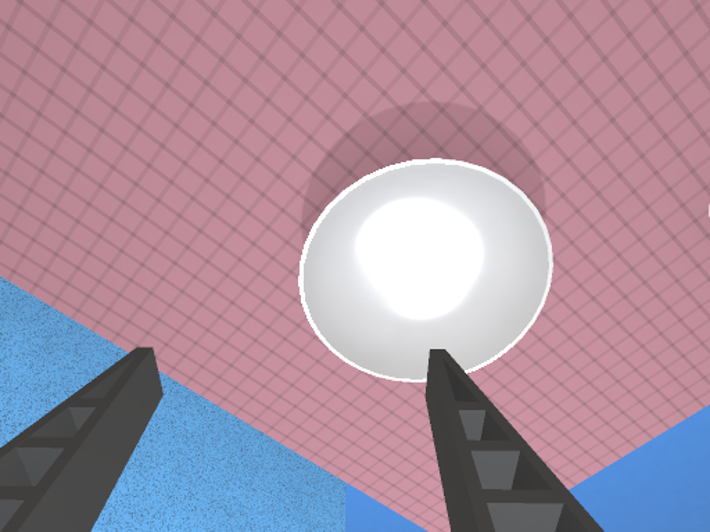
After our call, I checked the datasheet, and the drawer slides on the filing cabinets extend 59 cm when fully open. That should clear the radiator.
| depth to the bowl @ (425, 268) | 38.7 cm. |
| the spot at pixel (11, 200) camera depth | 36.3 cm. |
